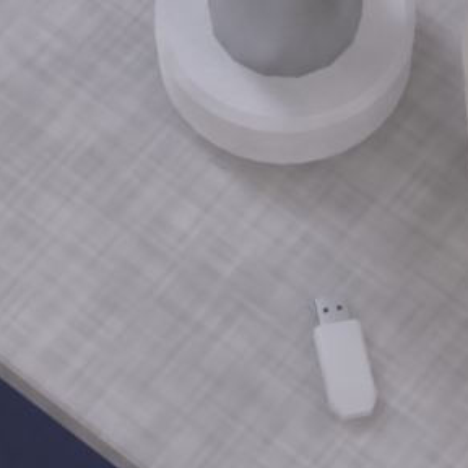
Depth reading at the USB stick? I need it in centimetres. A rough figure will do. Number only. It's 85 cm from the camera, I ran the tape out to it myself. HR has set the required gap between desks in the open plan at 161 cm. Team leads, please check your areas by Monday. 85
